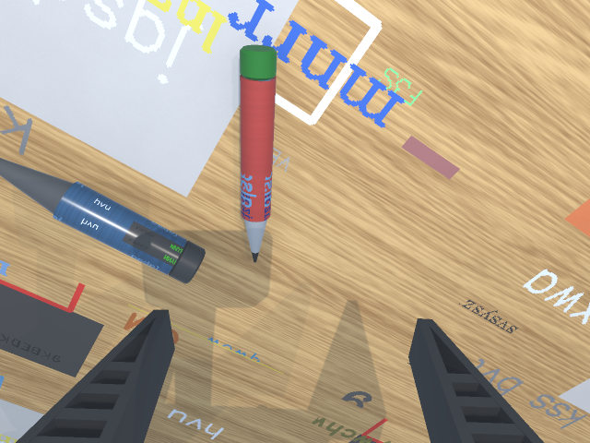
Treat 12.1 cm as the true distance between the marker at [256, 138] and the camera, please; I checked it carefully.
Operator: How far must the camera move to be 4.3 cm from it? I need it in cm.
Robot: 7.8 cm
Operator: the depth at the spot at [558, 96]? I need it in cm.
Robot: Approx. 12 cm
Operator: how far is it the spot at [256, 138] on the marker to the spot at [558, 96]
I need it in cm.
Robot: Approx. 8.9 cm
